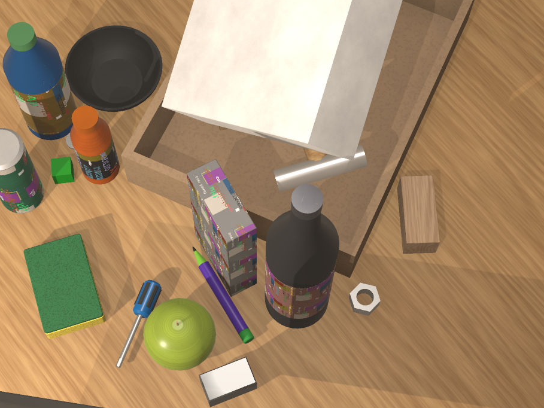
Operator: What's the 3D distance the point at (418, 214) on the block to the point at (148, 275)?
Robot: approximately 33 cm
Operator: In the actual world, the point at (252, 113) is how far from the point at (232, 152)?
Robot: approximately 18.7 cm
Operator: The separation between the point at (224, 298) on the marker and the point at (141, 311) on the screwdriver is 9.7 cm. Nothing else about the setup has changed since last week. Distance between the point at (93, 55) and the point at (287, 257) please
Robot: approximately 46.4 cm
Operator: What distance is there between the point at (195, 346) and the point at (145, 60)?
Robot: approximately 40.3 cm
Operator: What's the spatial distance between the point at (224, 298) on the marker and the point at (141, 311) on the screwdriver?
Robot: 9.7 cm
